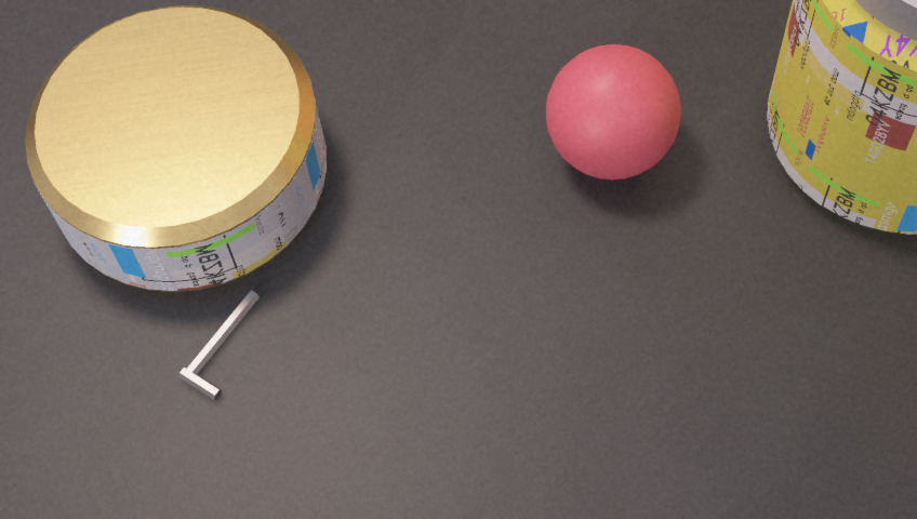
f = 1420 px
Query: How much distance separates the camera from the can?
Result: 40.6 centimetres
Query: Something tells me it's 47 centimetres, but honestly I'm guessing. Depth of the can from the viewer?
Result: 40.6 centimetres
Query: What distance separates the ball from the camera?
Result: 40.3 centimetres
